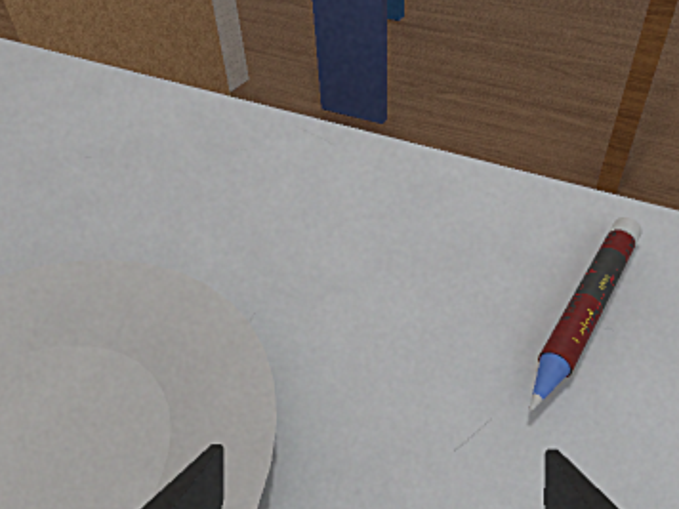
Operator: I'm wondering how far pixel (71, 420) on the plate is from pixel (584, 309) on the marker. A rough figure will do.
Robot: roughly 9 inches
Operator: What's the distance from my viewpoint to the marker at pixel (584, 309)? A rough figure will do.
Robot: roughly 10 inches
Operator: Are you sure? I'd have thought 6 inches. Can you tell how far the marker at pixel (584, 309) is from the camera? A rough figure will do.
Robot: roughly 10 inches
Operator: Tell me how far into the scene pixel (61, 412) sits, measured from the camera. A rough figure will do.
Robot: roughly 10 inches
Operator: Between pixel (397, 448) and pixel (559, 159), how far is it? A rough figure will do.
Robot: roughly 68 inches
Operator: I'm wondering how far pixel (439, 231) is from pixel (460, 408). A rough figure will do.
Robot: roughly 4 inches
